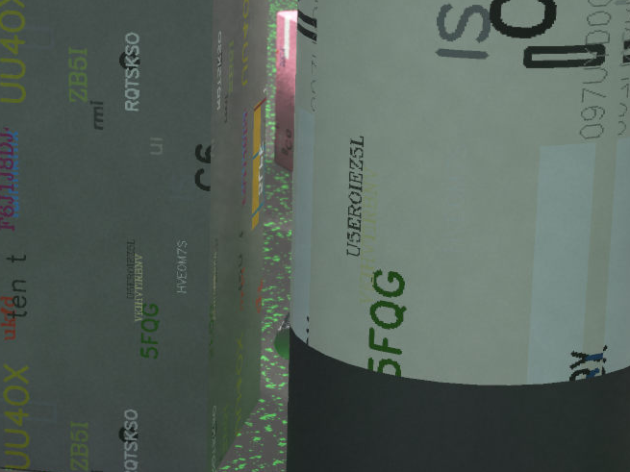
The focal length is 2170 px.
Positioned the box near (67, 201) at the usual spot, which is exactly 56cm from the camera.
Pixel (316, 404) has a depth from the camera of 55cm.
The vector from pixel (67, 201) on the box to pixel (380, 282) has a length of 9cm.
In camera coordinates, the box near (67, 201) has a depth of 56cm.
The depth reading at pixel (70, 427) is 58cm.
